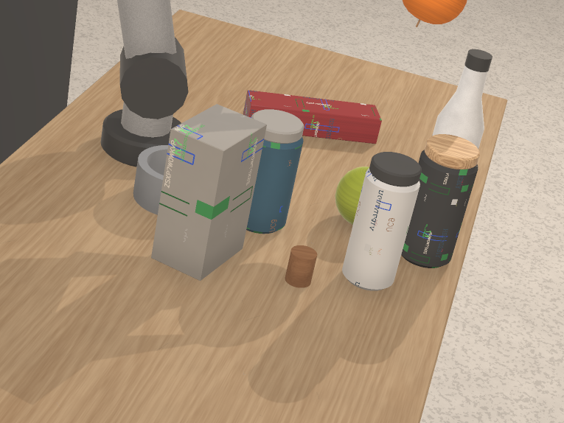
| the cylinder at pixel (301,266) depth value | 1.34 meters. |
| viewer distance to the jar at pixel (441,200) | 1.39 meters. |
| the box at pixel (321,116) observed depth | 1.69 meters. |
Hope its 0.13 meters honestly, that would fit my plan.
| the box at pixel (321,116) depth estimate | 1.69 meters. |
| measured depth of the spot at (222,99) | 1.76 meters. |
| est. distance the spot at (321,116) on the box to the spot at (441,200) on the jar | 0.34 meters. |
